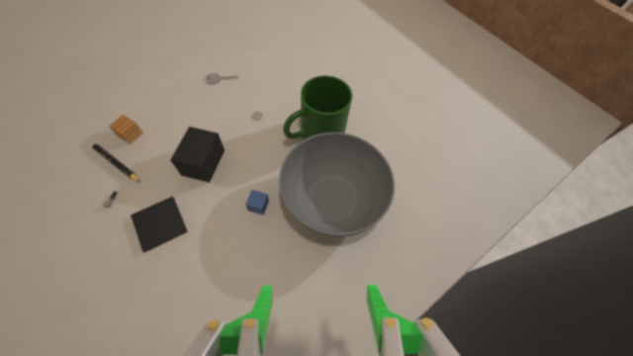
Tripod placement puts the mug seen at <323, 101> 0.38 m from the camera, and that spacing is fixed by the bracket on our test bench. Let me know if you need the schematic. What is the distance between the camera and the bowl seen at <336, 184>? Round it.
The camera is 0.35 m from the bowl seen at <336, 184>.
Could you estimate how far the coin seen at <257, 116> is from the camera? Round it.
The depth is 0.39 m.
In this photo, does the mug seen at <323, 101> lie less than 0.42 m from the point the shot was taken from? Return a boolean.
True
